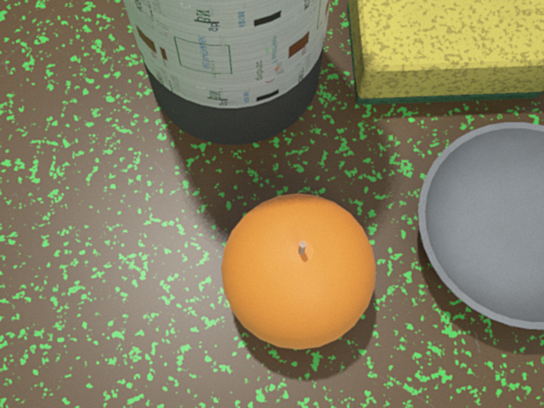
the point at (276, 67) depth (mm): 287
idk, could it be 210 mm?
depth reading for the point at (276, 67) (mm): 287
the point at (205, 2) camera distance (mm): 237
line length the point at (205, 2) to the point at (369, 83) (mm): 119
